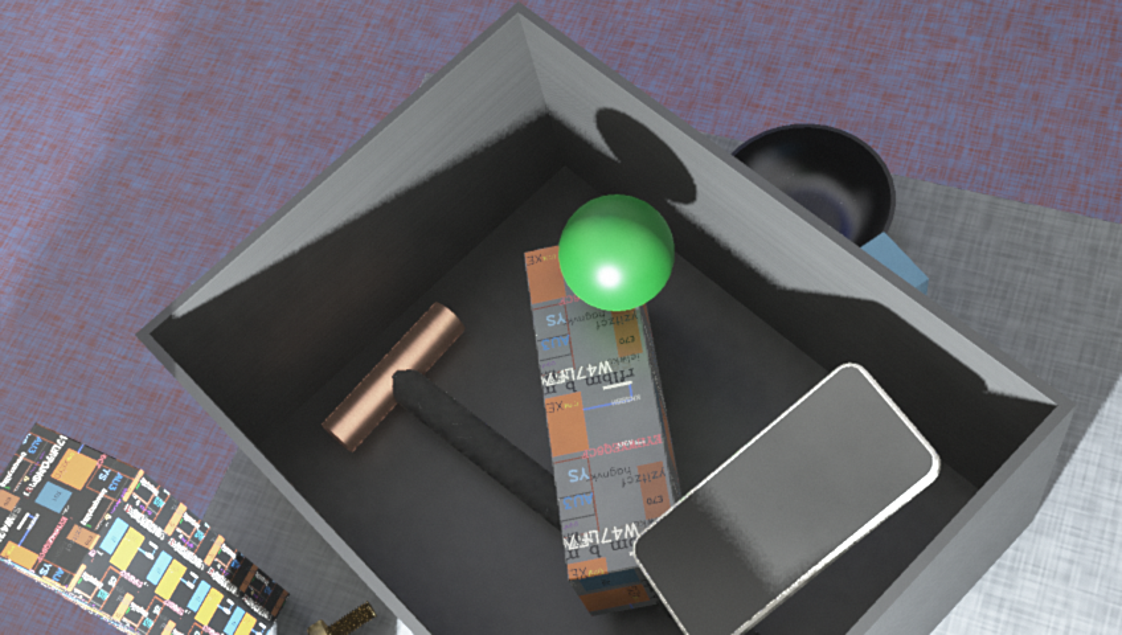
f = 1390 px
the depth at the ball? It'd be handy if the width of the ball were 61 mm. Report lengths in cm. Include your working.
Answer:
Actual size ≈ 6.4 cm
Endpoints: (576, 292), (656, 212)
Size in pixels = √((656 − 576)² + (292 − 212)²) = 113 px
Distance from the camera = focal length × actual size ÷ size in pixels = 1390 × 6.4 ÷ 113 = 78.7 cm
